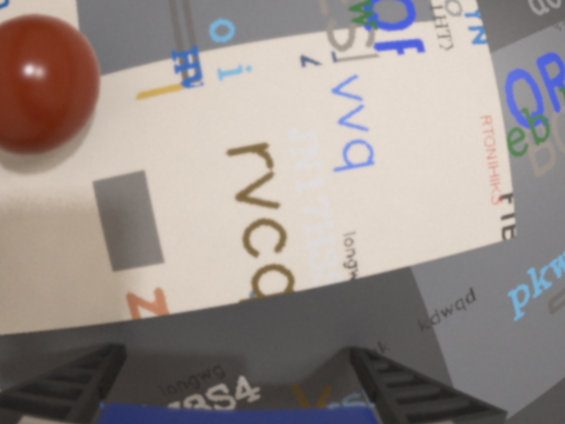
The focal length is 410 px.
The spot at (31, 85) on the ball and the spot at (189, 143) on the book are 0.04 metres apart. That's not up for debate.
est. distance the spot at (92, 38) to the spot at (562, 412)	0.22 metres.
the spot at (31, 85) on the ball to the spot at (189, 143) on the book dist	0.04 metres.
